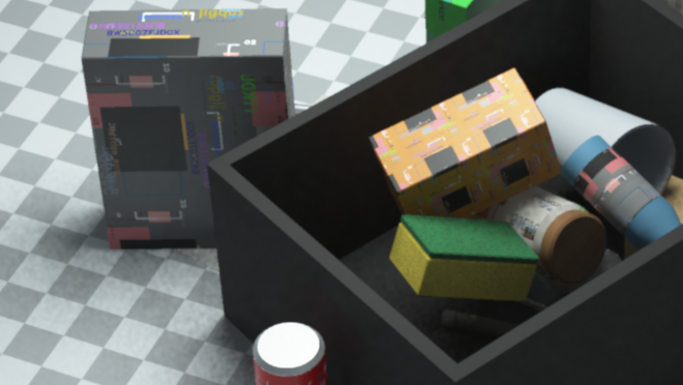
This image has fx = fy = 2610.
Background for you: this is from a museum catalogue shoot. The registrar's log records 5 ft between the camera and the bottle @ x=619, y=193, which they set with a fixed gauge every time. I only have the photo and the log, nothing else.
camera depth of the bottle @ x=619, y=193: 5 ft
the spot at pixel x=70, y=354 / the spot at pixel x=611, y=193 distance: 1 ft
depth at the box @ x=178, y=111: 5 ft
